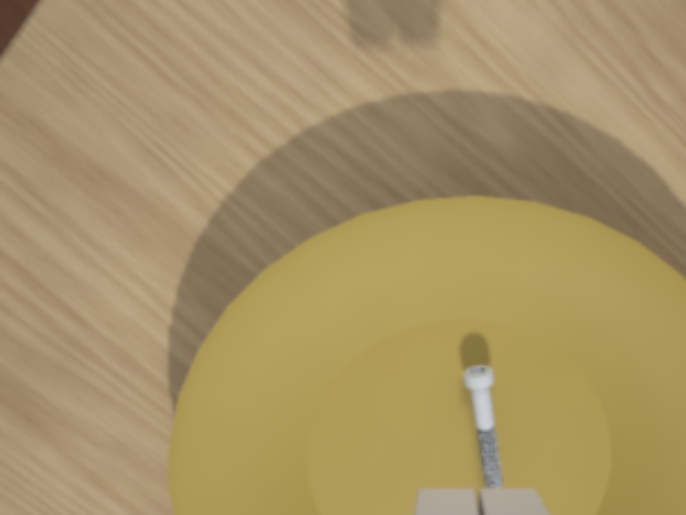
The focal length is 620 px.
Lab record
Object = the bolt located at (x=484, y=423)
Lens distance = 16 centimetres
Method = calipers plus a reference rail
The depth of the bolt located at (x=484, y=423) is 16 centimetres.
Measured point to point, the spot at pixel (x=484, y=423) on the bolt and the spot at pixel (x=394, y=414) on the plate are 2.5 centimetres apart.
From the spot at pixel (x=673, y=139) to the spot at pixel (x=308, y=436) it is 12.4 centimetres.
